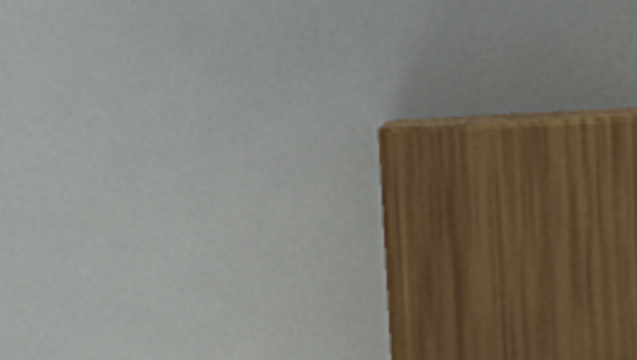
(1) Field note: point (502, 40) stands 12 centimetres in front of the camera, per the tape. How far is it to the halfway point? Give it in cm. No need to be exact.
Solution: It works out to 6 centimetres.
